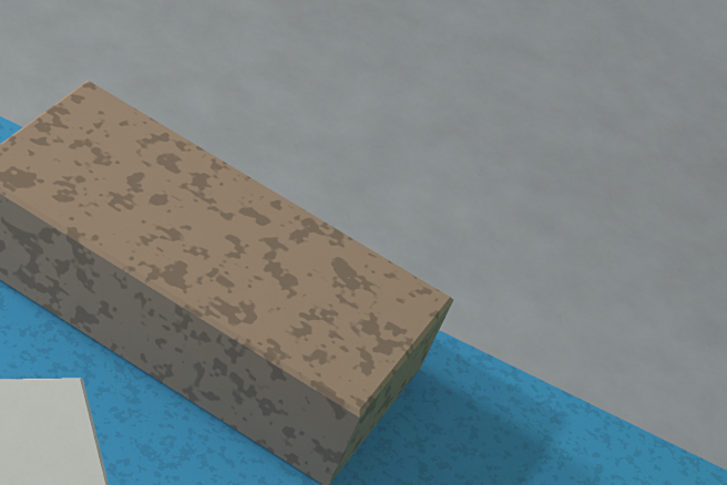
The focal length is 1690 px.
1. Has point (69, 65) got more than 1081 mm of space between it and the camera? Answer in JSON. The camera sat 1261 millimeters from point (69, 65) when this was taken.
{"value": true}
